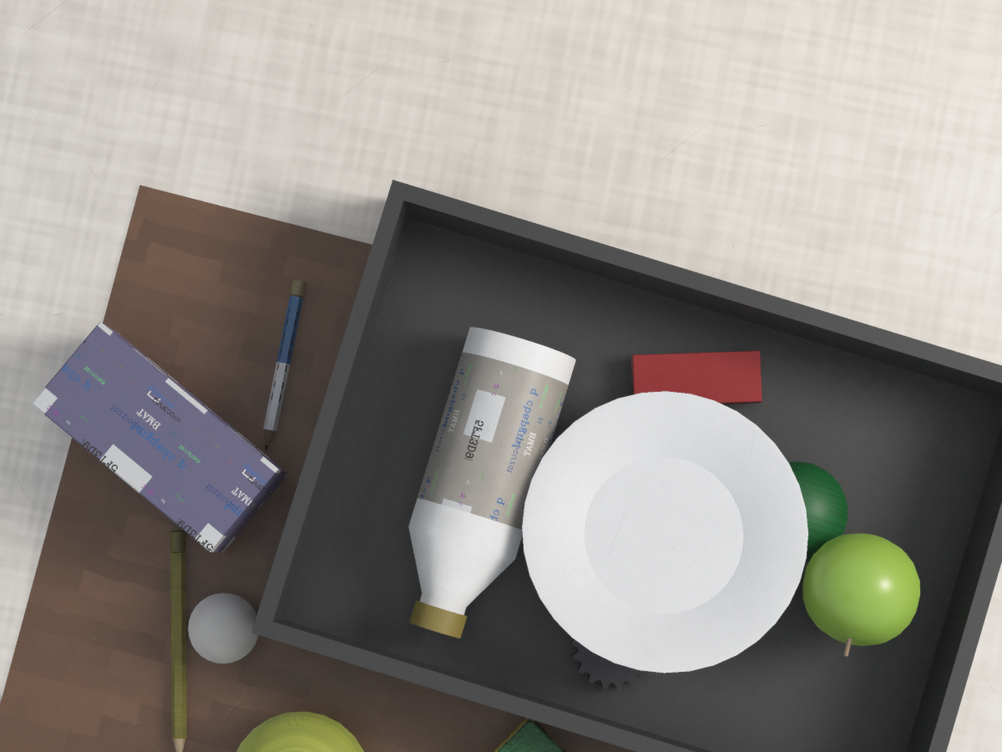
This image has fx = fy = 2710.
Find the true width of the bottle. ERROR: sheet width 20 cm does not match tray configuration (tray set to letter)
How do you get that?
Depth ≈ 150.4 cm
Edge pixels: (426, 469), (525, 499)
Size in pixels = √((525 - 426)² + (499 - 469)²) = 103 px
True size = depth × size in pixels / focal length = 150.4 × 103 / 2710 = 5.7 cm
